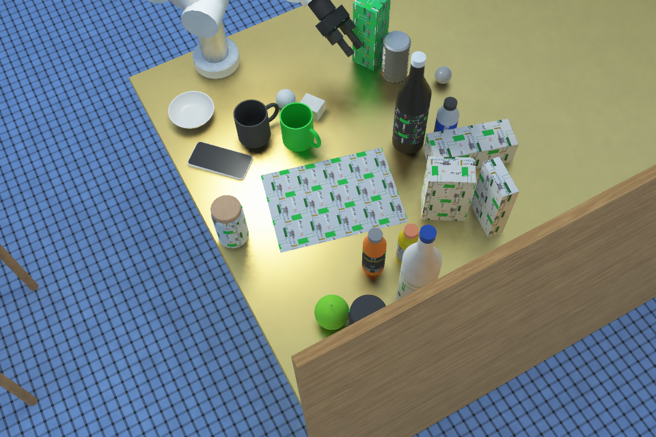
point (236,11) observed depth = 2.935 meters
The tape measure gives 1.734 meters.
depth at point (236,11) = 1.734 meters
